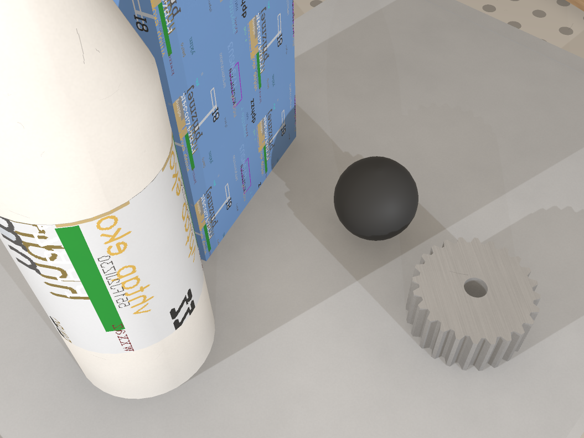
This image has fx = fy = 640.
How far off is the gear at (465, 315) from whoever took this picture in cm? 26
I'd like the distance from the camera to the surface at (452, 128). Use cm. 36
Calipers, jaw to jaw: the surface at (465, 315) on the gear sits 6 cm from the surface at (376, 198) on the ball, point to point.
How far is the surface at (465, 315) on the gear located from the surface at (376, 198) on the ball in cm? 6
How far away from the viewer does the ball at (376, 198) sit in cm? 27
